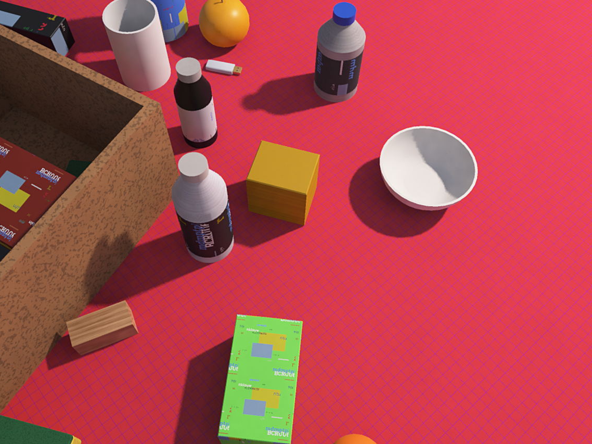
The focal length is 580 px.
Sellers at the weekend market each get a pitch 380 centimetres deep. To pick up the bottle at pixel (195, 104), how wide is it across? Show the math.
Depth ≈ 74.6 cm
Edge pixels: (176, 106), (212, 100)
Size in the image = √((212 - 176)² + (106 - 100)²) = 36 px
Real size = depth · size in the image / focal length = 74.6 · 36 / 580 = 4.6 cm
